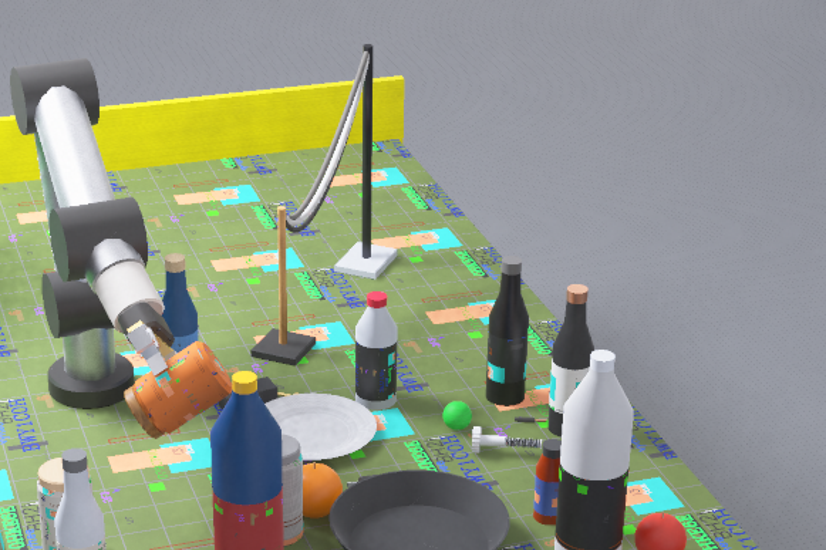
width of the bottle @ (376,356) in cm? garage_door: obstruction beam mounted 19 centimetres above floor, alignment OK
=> 6
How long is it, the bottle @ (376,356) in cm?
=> 18
